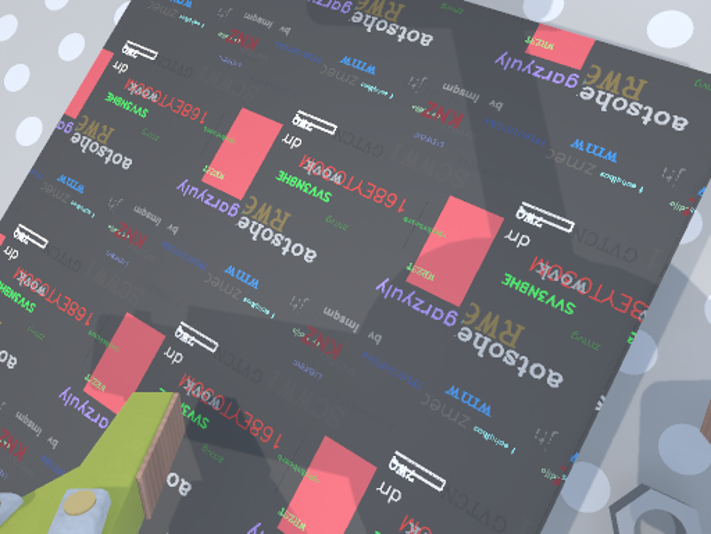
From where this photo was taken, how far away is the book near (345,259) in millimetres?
Looks like 130 mm.
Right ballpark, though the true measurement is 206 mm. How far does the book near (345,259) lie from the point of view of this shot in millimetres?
206 mm from the camera.
